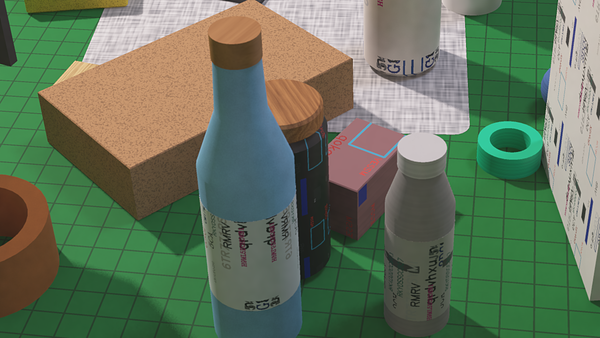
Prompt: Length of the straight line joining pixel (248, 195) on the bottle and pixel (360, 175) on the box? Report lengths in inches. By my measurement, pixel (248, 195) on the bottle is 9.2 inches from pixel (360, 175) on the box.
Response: 9.2

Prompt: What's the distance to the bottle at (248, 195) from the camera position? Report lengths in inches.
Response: 37.6

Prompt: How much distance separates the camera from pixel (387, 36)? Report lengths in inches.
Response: 54.3

